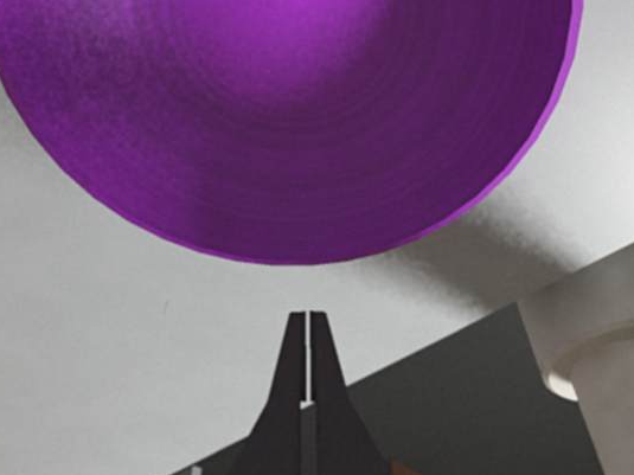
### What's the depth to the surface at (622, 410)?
About 11.3 in.

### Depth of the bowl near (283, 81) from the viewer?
About 8.3 in.

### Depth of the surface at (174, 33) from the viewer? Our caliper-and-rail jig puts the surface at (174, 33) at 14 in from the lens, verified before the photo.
14 in.

